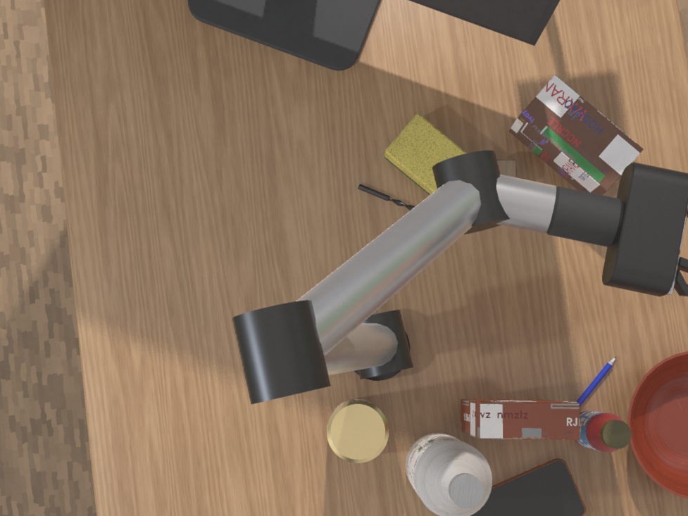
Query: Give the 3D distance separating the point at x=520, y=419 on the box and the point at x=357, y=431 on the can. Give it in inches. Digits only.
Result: 6.8
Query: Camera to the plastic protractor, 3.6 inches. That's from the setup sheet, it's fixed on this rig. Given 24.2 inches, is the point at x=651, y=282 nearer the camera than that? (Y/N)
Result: N
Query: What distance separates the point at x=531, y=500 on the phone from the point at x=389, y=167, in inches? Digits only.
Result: 16.7
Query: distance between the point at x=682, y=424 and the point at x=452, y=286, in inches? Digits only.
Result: 12.2
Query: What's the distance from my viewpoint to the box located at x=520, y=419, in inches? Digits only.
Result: 42.8
